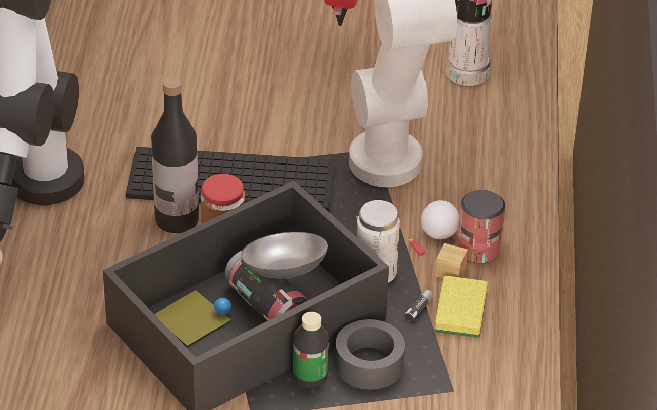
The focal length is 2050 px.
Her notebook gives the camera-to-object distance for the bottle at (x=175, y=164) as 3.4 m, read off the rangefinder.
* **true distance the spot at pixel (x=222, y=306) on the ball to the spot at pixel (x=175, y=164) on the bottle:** 0.26 m
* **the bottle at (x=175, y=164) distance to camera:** 3.4 m
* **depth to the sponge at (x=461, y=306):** 3.35 m
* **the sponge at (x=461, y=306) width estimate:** 0.07 m
